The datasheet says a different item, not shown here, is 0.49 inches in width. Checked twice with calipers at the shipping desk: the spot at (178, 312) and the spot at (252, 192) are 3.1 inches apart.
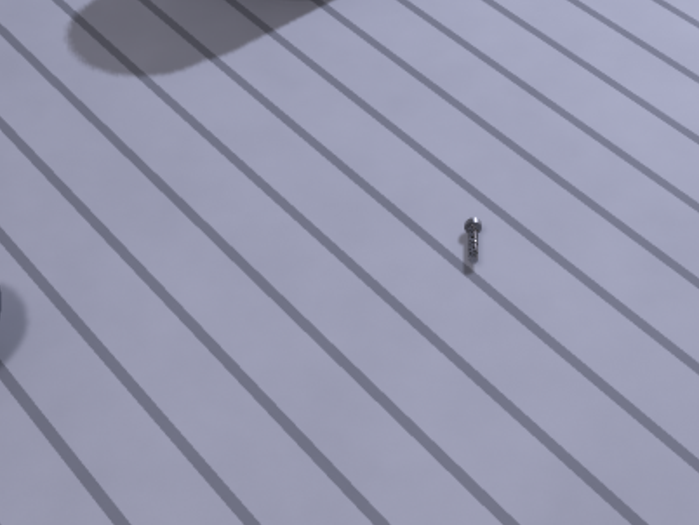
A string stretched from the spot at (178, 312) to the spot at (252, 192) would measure 3.1 inches.
